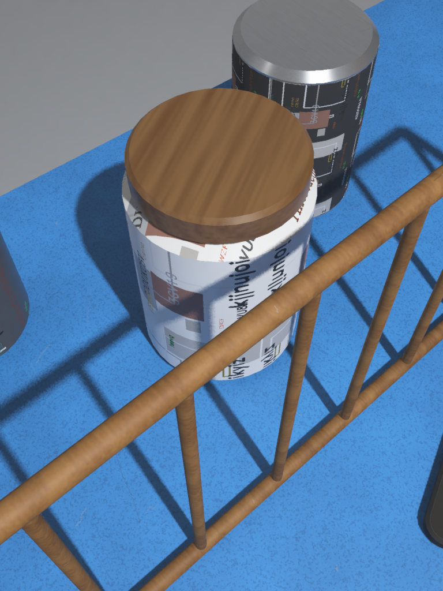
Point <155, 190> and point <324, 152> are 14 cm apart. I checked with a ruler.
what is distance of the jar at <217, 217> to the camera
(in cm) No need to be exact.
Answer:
25 cm.
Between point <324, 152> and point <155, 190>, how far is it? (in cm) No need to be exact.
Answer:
14 cm.
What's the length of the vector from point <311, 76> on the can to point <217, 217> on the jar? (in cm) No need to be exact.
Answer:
11 cm.
